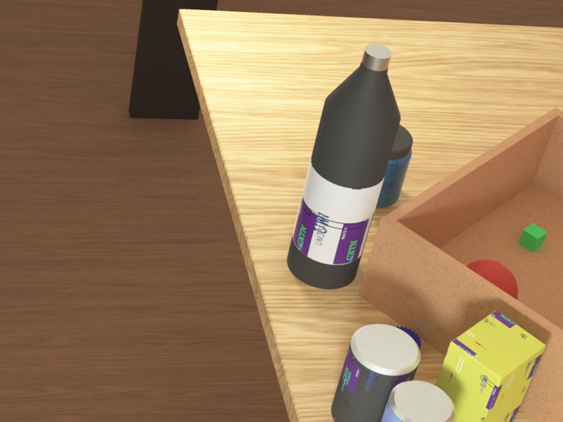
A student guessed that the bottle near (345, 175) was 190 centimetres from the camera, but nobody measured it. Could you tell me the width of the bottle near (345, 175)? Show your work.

Distance: about 146.1 cm
Edges: (311, 155), (384, 176)
Size in the image = sqrt((384 - 311)^2 + (176 - 155)^2) = 76 px
Focal length: about 1280 px
Real size = distance * size in the image / focal length = 146.1 * 76 / 1280 = 8.7 cm
